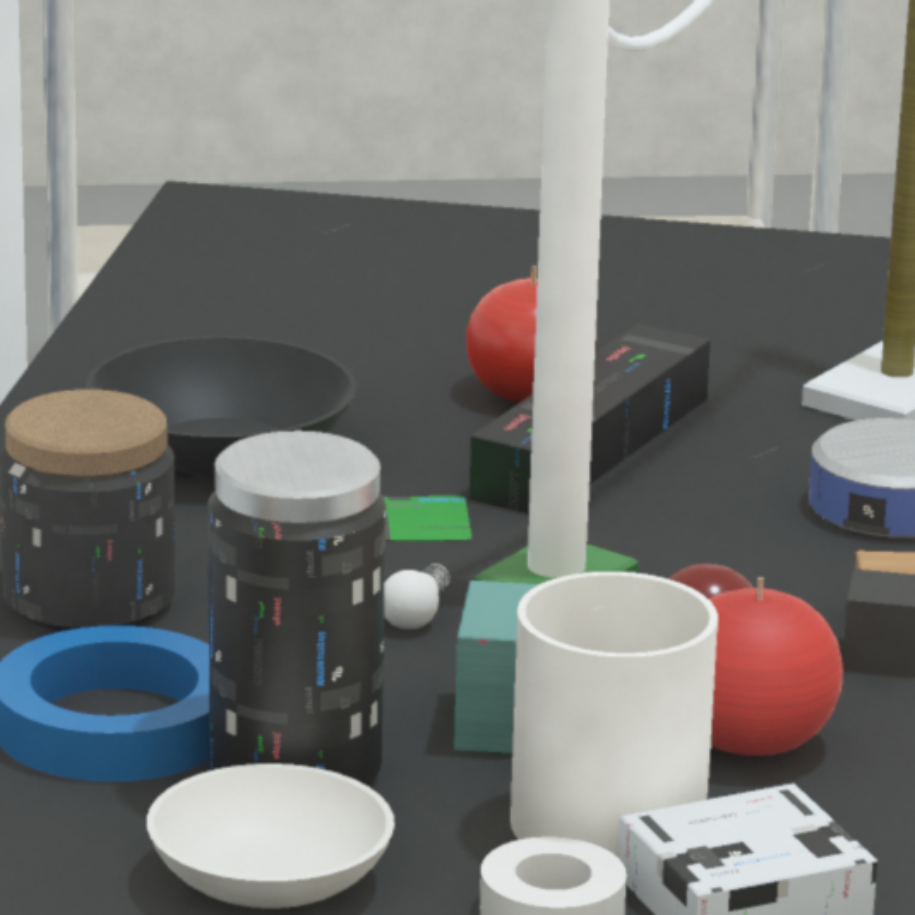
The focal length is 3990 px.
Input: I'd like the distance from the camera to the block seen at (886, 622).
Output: 1.85 m
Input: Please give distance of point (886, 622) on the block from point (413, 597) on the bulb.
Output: 0.22 m
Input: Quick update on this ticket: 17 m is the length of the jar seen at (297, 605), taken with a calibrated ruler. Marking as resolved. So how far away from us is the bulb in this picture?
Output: 1.88 m
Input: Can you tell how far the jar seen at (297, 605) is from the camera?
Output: 1.68 m
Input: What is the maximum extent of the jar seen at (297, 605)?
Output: 17 m can't be right. It looks like about 0.14 m.
